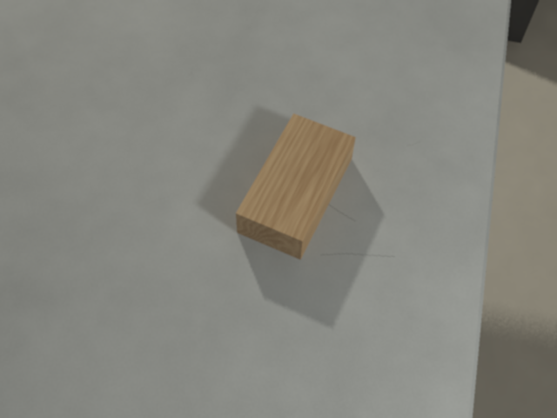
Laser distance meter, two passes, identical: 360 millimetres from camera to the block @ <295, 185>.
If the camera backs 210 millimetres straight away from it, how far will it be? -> That would be 570 millimetres.
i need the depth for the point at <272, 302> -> The depth is 350 millimetres.
